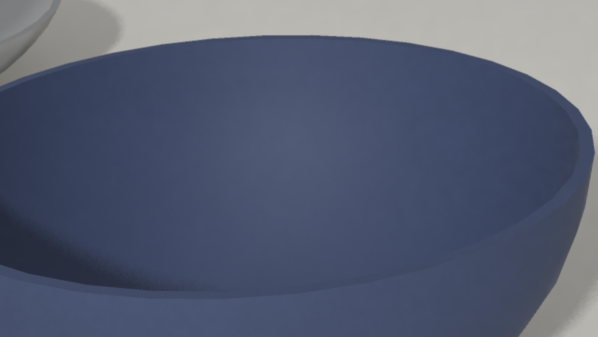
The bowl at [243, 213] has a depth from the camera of 42 cm.
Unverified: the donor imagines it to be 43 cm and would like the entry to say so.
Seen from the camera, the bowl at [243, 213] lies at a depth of 42 cm.
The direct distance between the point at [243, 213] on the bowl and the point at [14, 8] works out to 21.8 cm.
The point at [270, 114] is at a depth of 42.4 cm.
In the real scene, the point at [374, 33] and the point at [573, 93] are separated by 10 cm, point to point.
